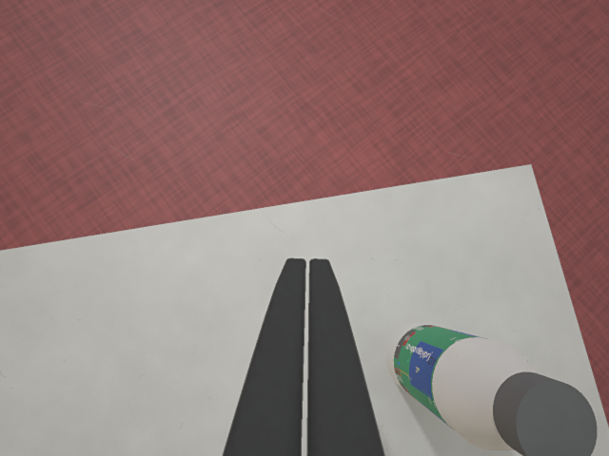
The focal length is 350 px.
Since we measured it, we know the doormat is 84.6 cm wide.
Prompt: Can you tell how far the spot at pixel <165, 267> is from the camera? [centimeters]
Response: ~23 cm

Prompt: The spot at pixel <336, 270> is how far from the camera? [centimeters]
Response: ~23.9 cm

